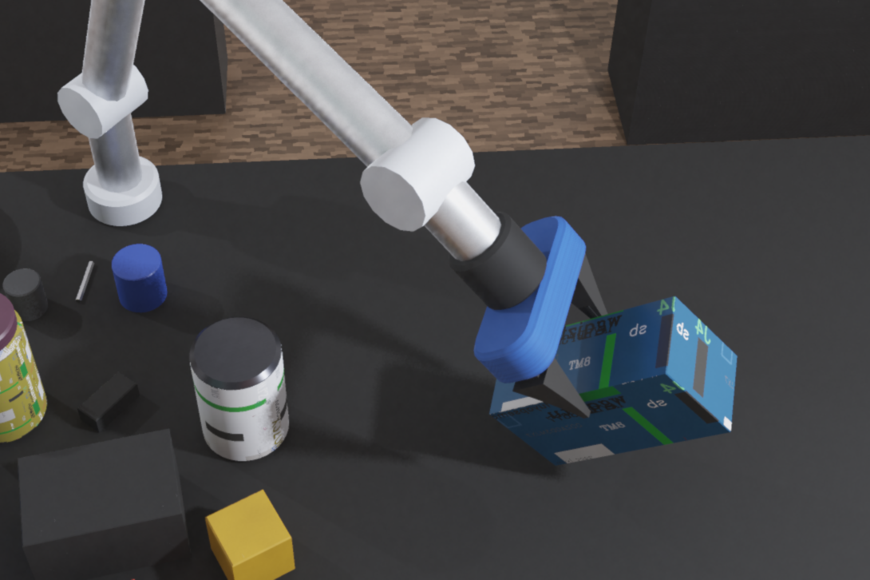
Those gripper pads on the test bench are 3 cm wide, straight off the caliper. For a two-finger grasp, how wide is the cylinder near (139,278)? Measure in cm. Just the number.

4.3

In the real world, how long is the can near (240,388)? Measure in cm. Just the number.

12.5

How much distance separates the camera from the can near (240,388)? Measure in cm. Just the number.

105.8

